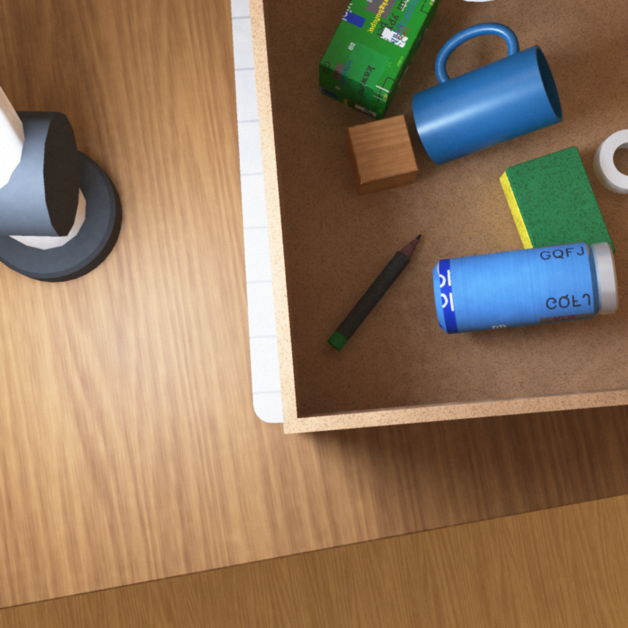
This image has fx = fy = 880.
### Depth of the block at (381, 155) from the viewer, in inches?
The camera sees the block at (381, 155) at a depth of 30.4 inches.

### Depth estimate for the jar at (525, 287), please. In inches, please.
The jar at (525, 287) sits 28.4 inches from the camera.

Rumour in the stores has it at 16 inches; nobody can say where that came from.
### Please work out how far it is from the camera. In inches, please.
In camera coordinates, the jar at (525, 287) has a depth of 28.4 inches.

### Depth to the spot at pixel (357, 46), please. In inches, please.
The z-distance from the camera to the spot at pixel (357, 46) is 30 inches.

